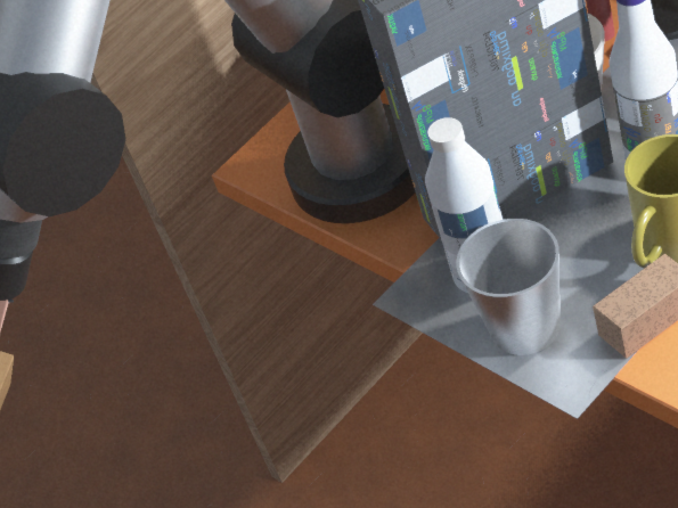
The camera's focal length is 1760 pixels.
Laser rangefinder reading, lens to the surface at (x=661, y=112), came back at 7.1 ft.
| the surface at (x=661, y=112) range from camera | 7.1 ft. |
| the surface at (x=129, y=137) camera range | 8.5 ft. |
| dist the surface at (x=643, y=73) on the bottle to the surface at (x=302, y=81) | 1.4 ft. |
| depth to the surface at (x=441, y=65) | 6.8 ft. |
